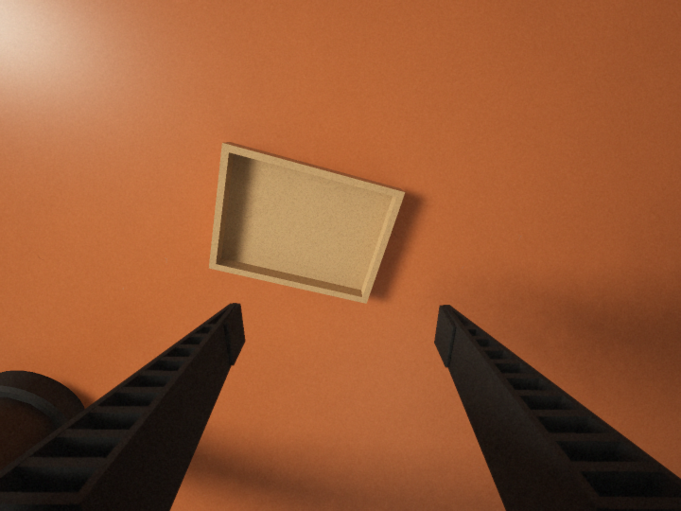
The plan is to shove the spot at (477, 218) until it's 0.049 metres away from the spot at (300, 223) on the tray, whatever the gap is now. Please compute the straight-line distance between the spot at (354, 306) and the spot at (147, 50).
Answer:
Roughly 0.213 metres.
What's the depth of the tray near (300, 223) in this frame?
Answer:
About 0.212 metres from the camera.
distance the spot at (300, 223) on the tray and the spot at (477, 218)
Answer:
Looks like 0.126 metres.
